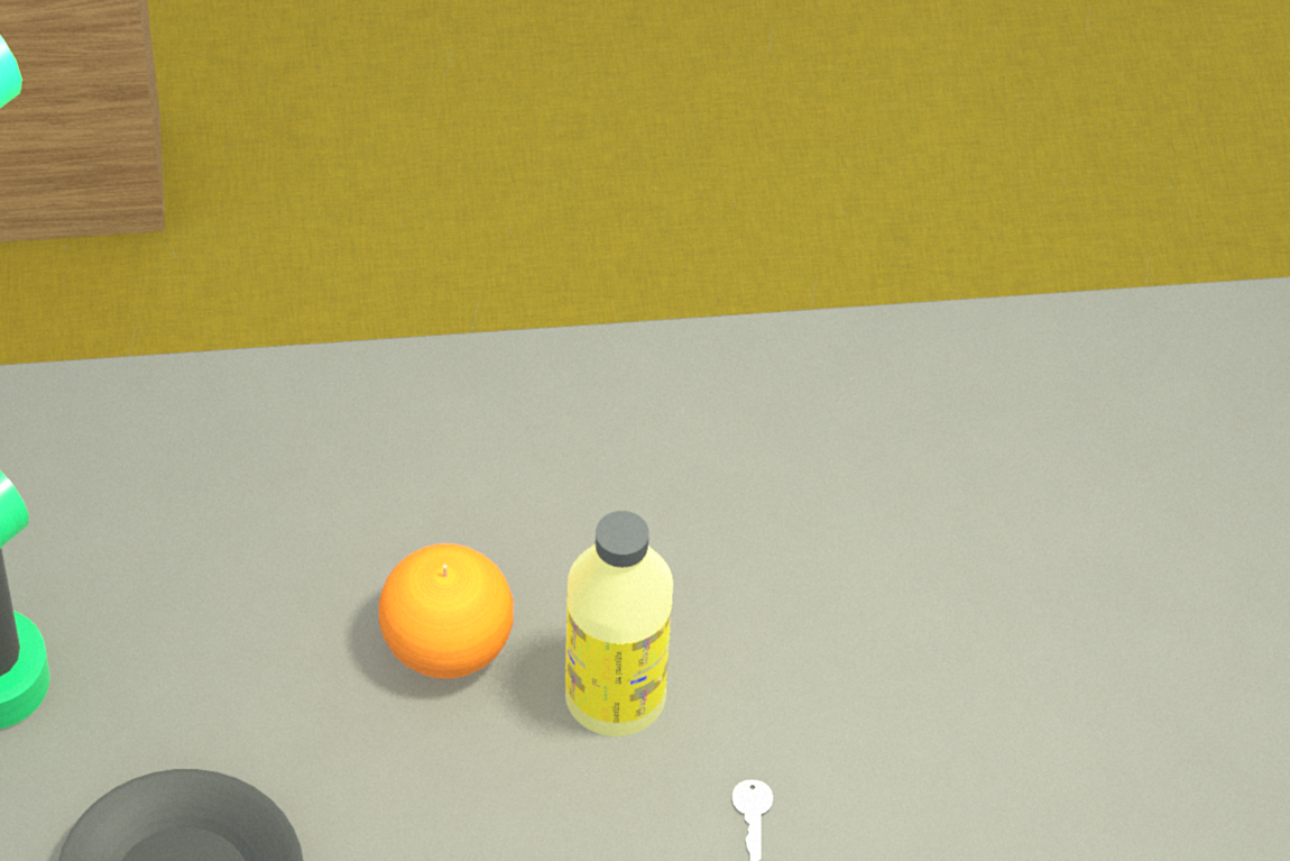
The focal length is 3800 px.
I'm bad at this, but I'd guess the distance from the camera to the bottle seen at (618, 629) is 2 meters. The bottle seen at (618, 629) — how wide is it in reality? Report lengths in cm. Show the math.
Distance from the camera: about 216.8 cm
Opposite edges: (567, 621), (670, 625)
Apparent span = sqrt((670 - 567)^2 + (625 - 621)^2) = 103 px
Actual span = distance from the camera * apparent span / focal length = 216.8 * 103 / 3800 = 5.9 cm
